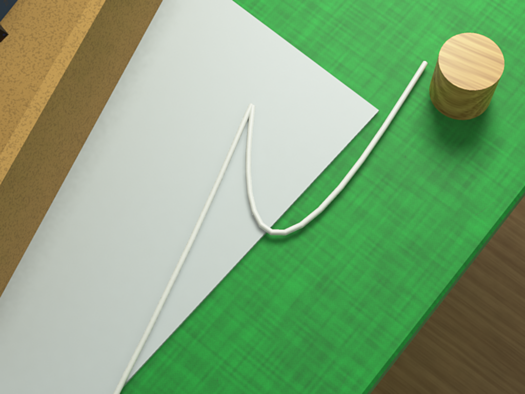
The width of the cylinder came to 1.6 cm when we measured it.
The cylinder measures 1.6 cm across.
